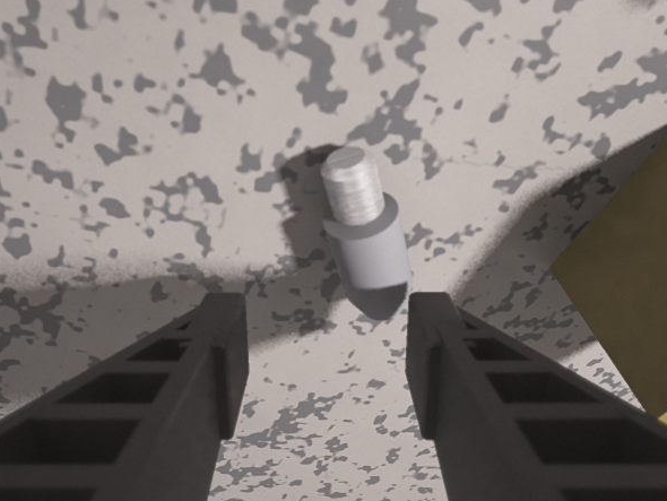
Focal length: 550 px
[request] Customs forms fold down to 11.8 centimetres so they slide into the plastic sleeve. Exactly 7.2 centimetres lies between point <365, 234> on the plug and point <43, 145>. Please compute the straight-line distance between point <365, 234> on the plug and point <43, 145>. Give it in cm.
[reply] 7.2 centimetres.
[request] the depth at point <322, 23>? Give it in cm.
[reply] 11 centimetres.
